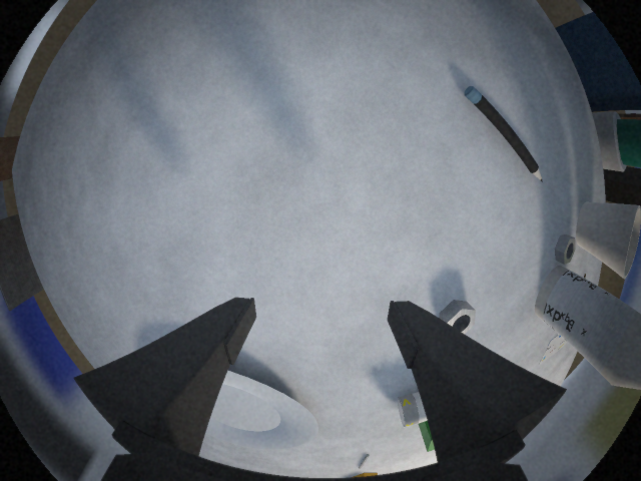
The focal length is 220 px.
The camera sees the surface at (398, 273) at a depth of 0.134 m.
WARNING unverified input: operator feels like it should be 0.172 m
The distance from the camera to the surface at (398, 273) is 0.134 m.
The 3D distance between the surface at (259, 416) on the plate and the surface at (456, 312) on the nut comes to 0.217 m.
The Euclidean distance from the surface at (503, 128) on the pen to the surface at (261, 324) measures 0.216 m.
